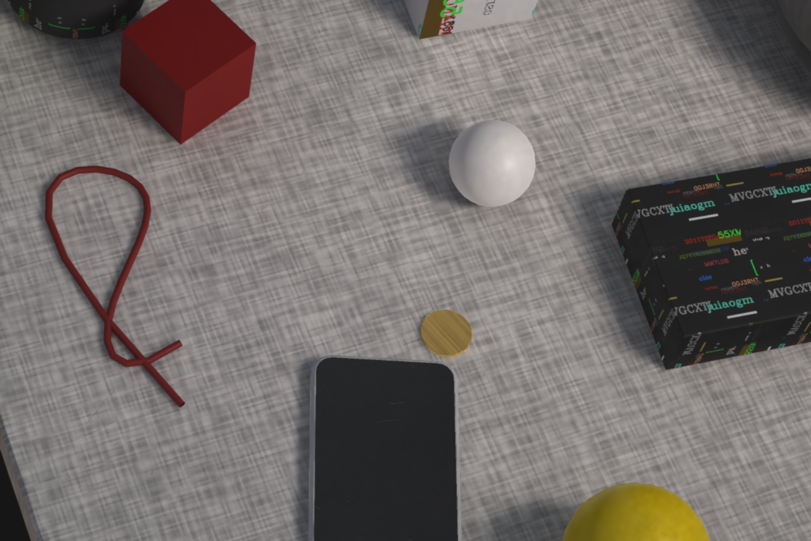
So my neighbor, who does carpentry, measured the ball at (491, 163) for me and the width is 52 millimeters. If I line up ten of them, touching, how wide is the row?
520 millimeters
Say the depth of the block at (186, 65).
Approximately 1268 millimeters
